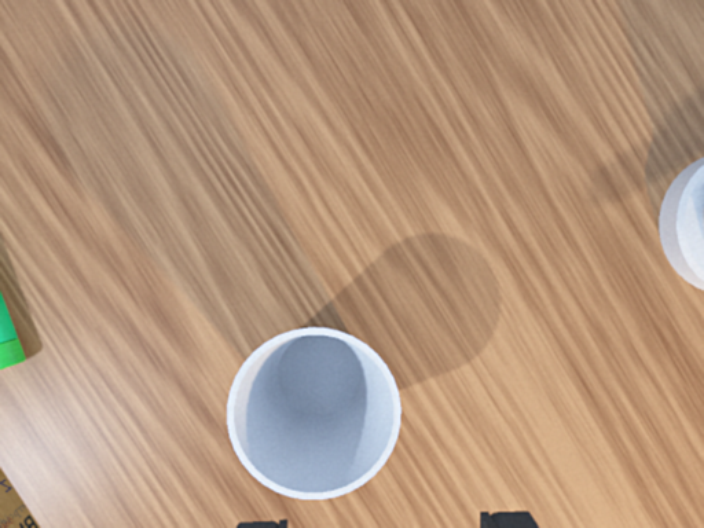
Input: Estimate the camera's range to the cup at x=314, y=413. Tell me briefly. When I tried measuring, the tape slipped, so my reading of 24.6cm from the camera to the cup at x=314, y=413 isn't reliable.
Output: About 32.5cm.
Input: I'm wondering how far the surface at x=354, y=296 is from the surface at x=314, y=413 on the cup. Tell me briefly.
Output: Around 7.6cm, point to point.
